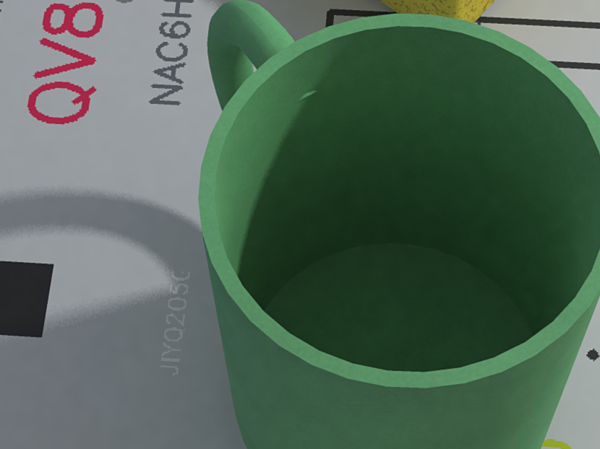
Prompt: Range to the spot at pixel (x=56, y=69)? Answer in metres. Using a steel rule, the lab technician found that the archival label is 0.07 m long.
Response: Its depth is about 0.412 m.

